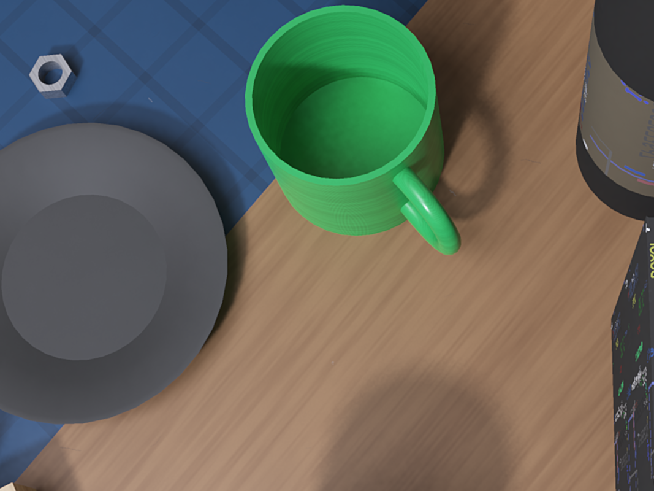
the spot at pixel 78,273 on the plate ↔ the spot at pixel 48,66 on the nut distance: 11.1 cm
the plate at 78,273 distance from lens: 67.7 cm
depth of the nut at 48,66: 70.7 cm
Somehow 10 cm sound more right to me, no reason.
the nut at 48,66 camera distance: 70.7 cm
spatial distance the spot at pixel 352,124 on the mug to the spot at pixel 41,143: 15.3 cm
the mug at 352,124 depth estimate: 67.9 cm
